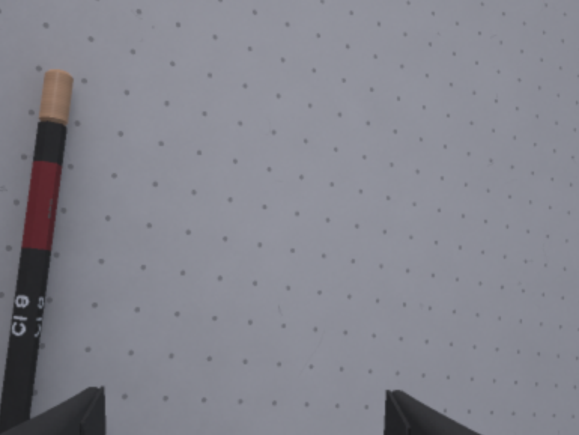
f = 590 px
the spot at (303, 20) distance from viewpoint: 19.4 cm
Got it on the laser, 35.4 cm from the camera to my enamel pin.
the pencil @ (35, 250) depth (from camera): 14 cm
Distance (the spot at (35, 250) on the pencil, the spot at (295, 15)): 11.1 cm
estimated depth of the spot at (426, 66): 22.1 cm
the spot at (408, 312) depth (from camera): 20.9 cm
